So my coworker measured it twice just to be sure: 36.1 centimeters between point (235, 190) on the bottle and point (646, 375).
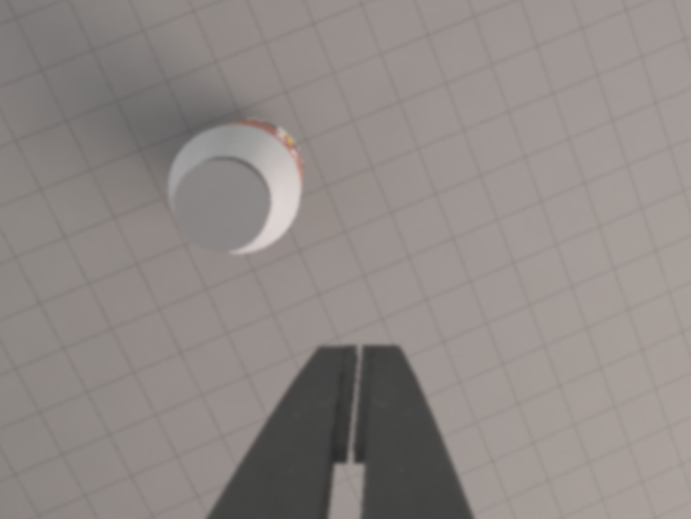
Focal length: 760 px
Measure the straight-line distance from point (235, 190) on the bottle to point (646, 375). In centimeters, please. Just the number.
36.1
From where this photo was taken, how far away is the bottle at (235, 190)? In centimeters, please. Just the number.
31.5
